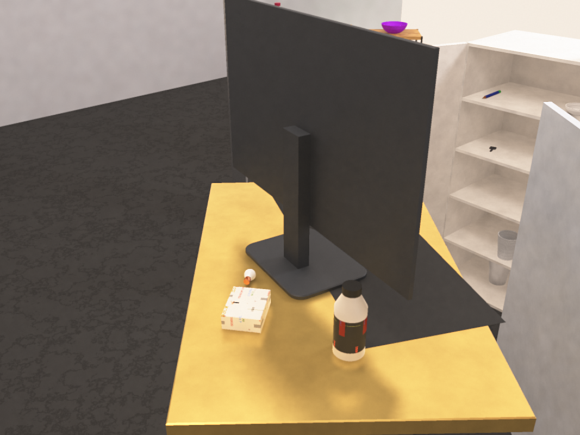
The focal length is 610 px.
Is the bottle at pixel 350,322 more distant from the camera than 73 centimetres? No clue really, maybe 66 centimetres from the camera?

yes

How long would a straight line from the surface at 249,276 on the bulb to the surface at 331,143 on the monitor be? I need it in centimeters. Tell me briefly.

Straight line: 30 centimetres.

